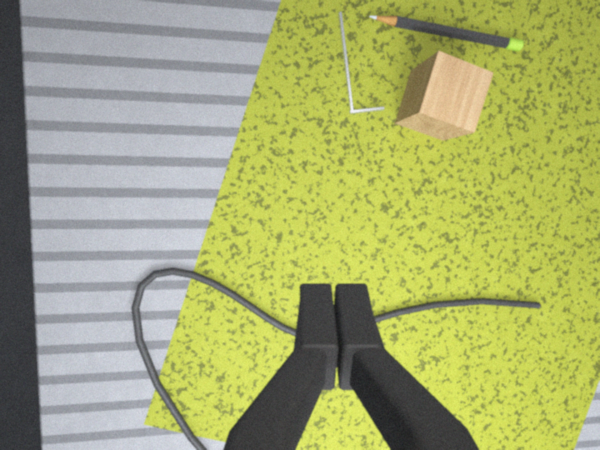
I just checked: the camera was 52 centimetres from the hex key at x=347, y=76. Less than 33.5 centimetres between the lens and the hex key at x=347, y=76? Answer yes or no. no
